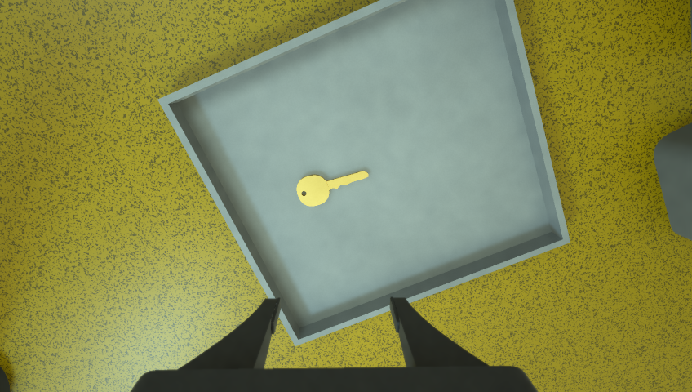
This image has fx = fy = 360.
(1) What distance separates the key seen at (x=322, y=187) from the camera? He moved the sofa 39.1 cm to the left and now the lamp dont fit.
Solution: Somewhere near 28.1 cm.
